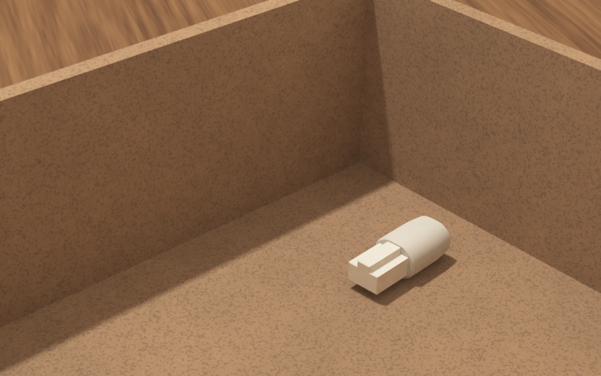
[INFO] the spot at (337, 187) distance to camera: 0.44 m
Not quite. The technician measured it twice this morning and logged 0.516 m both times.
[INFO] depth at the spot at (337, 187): 0.516 m
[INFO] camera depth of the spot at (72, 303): 0.443 m
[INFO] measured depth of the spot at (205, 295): 0.45 m
